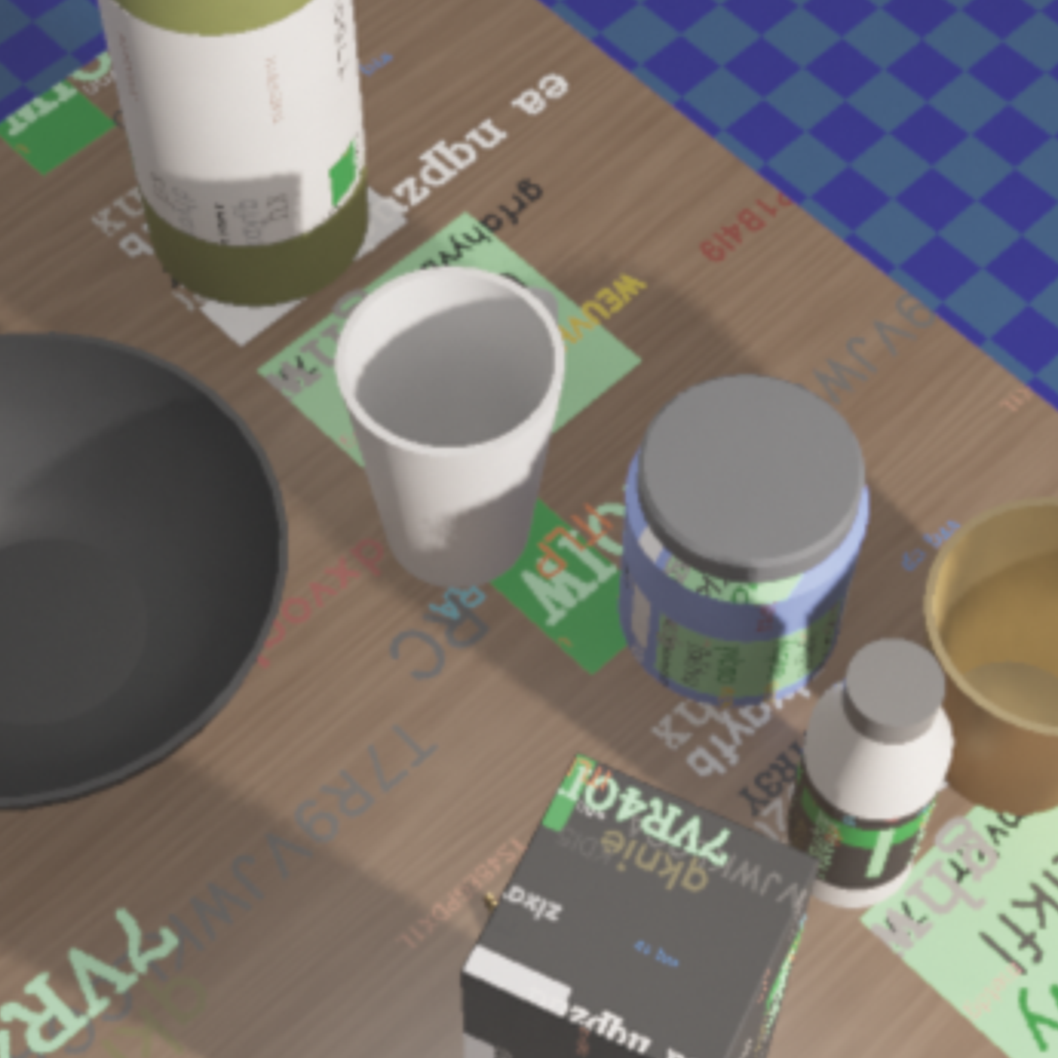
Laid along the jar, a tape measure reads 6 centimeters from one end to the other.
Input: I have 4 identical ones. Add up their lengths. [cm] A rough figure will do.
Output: 24
